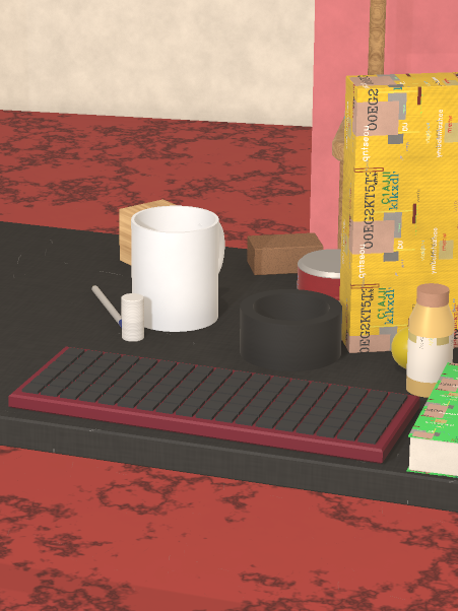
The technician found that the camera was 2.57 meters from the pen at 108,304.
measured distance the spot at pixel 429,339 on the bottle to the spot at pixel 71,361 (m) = 0.41
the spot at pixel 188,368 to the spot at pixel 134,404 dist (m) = 0.12
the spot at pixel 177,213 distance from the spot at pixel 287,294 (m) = 0.19
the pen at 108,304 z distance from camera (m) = 2.57
